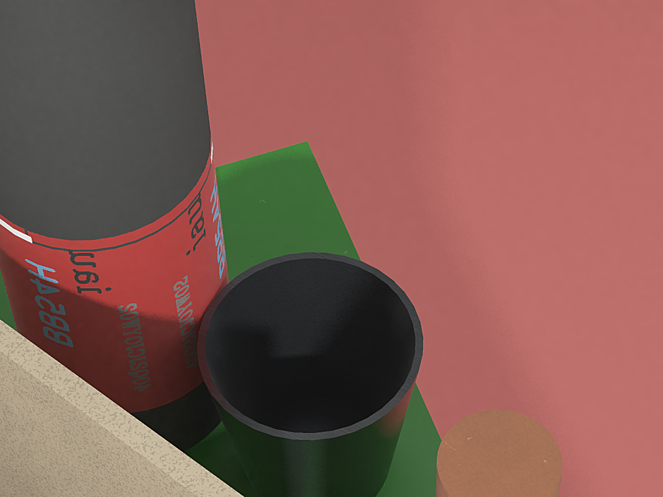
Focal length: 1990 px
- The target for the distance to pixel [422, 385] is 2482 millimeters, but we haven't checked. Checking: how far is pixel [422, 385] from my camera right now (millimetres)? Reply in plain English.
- Seen from the camera, pixel [422, 385] lies at a depth of 1830 millimeters.
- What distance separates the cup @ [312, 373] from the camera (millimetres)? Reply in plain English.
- Relative to the camera, the cup @ [312, 373] sits at a depth of 831 millimeters.
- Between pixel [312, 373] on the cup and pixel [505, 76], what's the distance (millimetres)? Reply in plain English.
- From pixel [312, 373] on the cup to pixel [505, 76] it is 1257 millimeters.
